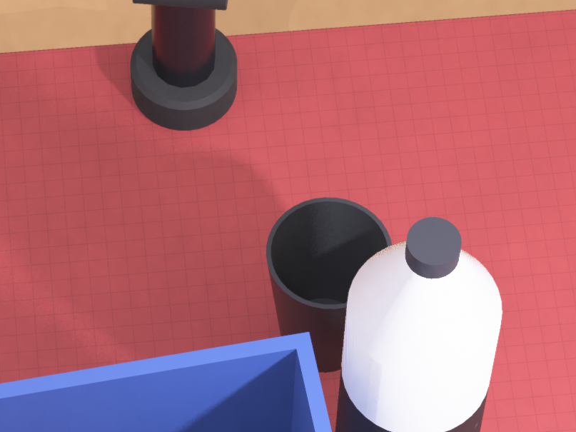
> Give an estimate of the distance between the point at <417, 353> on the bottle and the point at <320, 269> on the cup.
0.27 m
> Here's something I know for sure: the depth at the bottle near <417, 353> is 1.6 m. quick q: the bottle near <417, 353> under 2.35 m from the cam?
Yes
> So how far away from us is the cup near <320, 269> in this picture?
1.86 m
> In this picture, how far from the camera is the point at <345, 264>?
1.85 m
